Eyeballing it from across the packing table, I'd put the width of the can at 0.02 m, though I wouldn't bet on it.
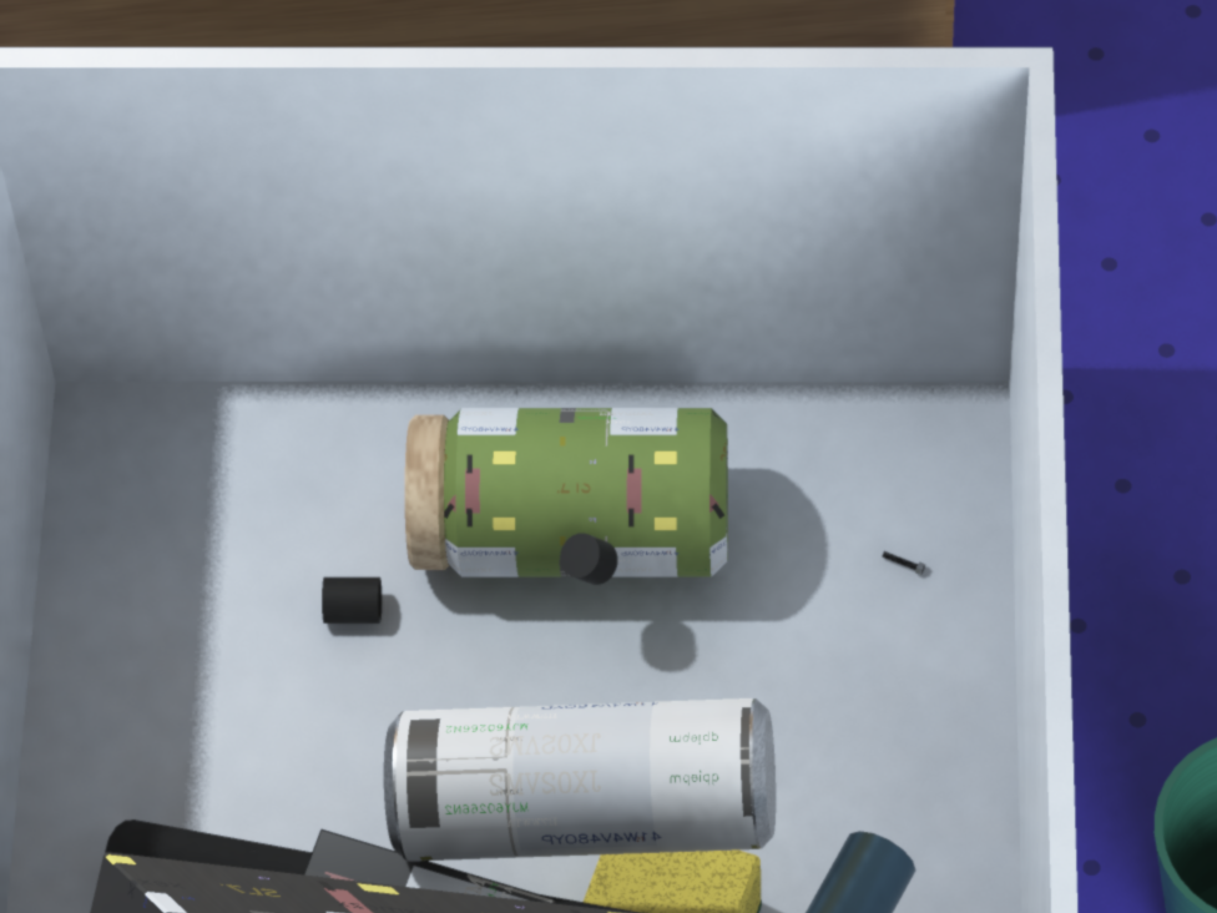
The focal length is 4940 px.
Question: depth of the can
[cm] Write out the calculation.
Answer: Actual size ≈ 5.2 cm
Edges: (577, 705), (582, 855)
Size in the image = √((582 − 577)² + (855 − 705)²) = 150 px
Distance = focal length × actual size / size in the image = 4940 × 5.2 / 150 = 171.3 cm
